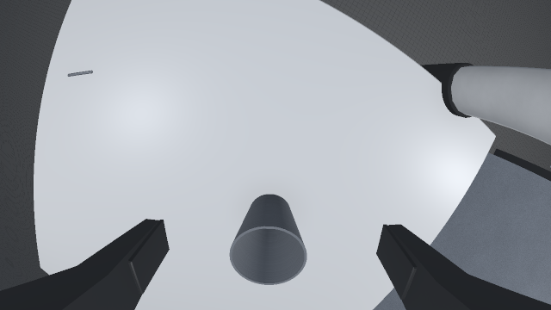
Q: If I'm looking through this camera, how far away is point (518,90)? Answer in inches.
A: 6.8in.
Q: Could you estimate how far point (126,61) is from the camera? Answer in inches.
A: 12.7in.
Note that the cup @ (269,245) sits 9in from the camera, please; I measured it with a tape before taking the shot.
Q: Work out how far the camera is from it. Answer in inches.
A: 9in.
